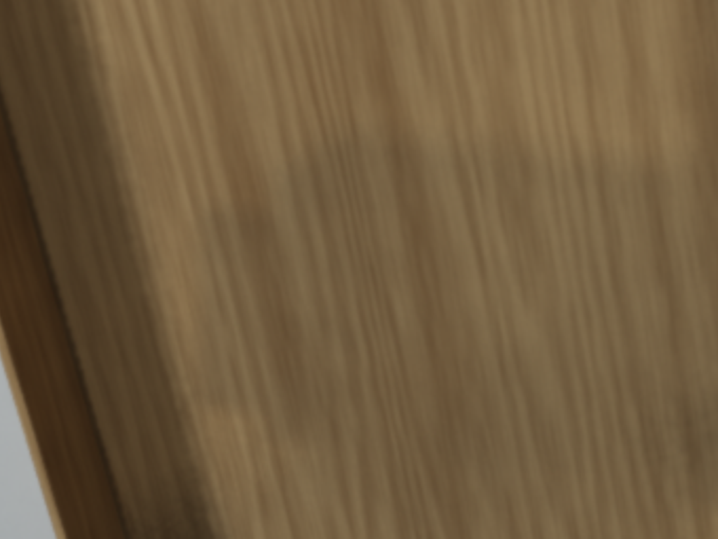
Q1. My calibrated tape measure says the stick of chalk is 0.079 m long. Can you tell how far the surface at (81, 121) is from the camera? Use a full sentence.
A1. The camera is separated from the surface at (81, 121) by 0.176 m.

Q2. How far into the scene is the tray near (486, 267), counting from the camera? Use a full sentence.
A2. In camera coordinates, the tray near (486, 267) has a depth of 0.17 m.

